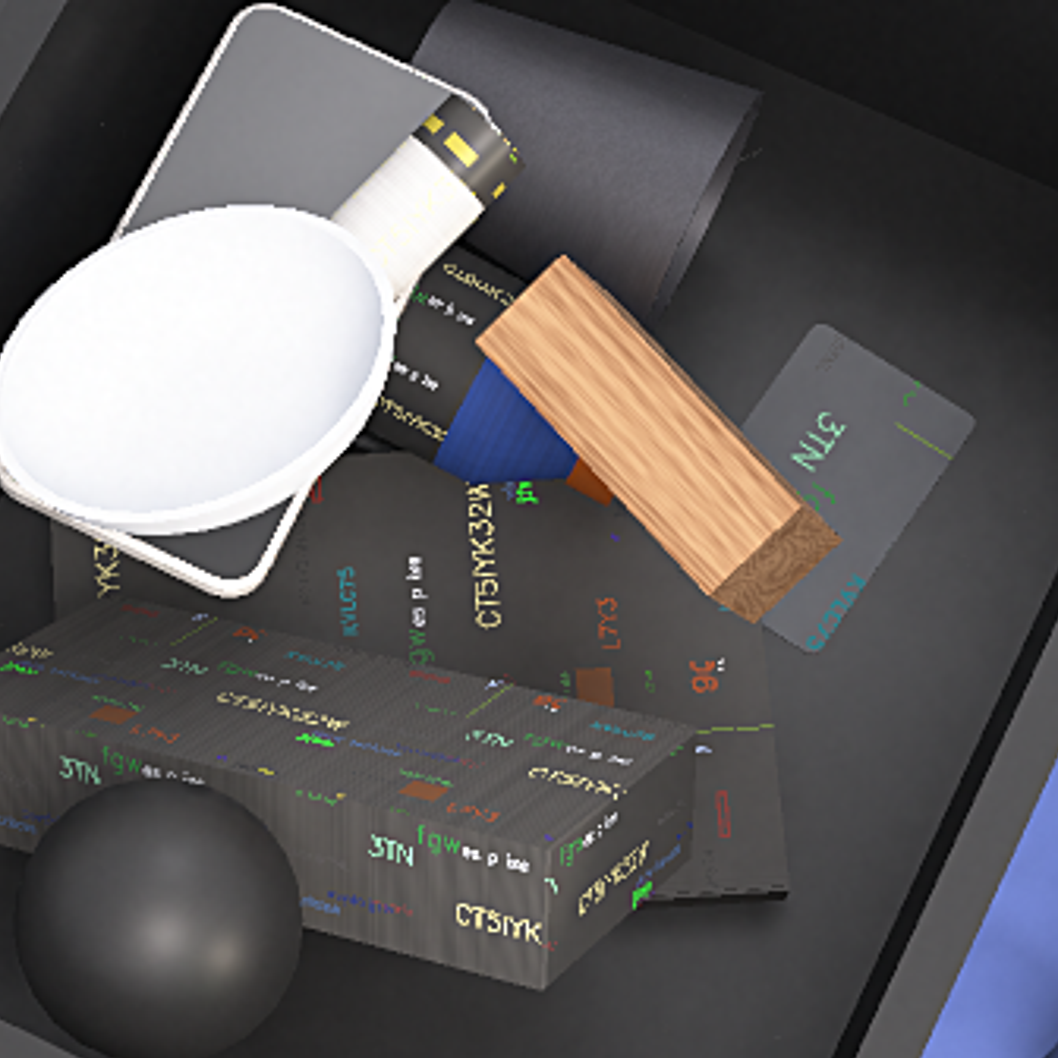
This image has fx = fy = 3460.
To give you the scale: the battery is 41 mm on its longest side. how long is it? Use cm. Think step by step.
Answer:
Actual size = 4.1 cm (your figure)
Answer: 4.1 cm
